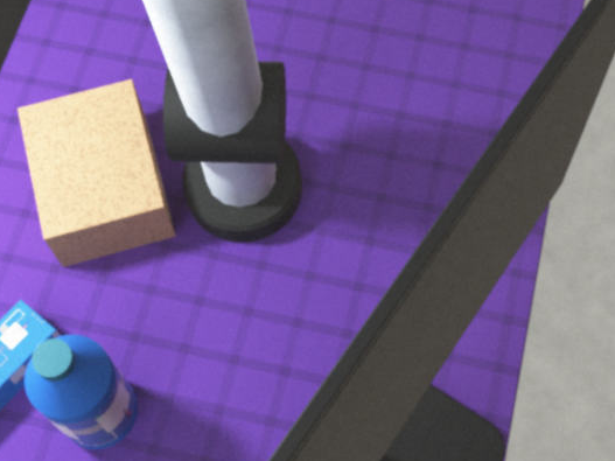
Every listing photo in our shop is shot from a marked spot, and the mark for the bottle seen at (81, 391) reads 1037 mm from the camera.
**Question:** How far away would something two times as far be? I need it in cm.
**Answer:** 207.4 cm

